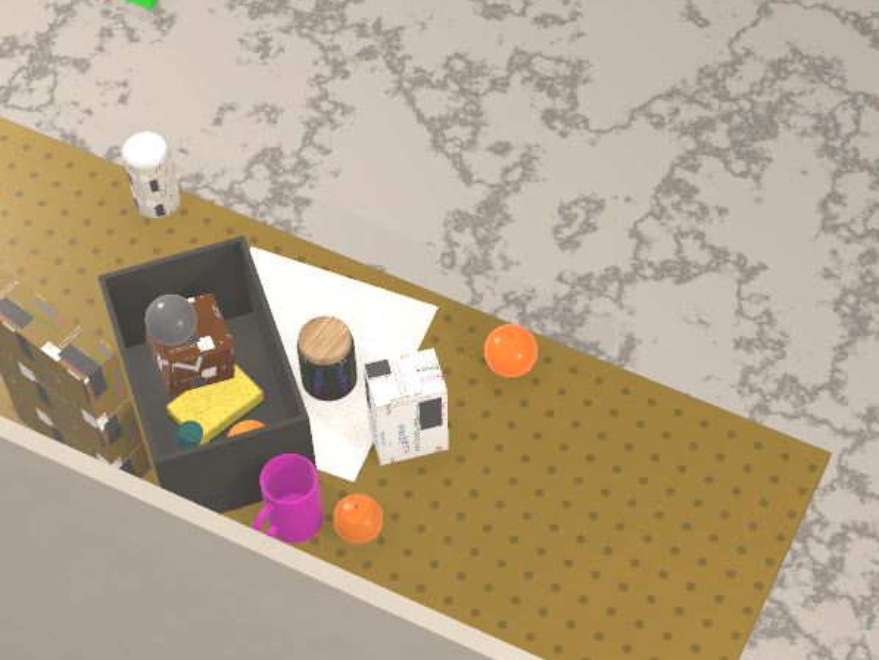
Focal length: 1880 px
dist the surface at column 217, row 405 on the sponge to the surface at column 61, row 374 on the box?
0.29m

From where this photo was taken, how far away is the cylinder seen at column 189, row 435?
2.46m

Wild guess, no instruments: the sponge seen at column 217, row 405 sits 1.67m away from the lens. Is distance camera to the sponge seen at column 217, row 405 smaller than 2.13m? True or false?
false

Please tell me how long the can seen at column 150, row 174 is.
0.13m

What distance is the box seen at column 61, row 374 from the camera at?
2.28m

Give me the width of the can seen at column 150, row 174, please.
0.06m

